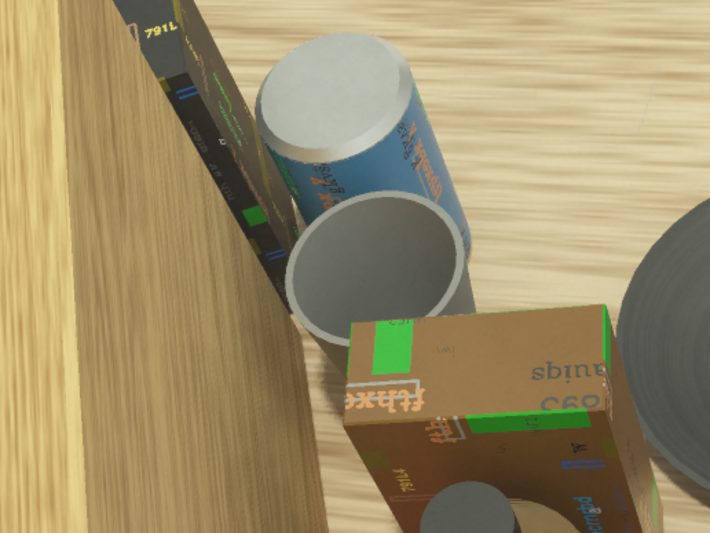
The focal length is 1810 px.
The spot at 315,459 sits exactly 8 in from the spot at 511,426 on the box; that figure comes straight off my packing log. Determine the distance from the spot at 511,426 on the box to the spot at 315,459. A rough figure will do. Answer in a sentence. A straight line from the spot at 511,426 on the box to the spot at 315,459 would be 8 in long.
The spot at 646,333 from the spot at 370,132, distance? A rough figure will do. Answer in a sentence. A straight line from the spot at 646,333 to the spot at 370,132 would be 6 in long.
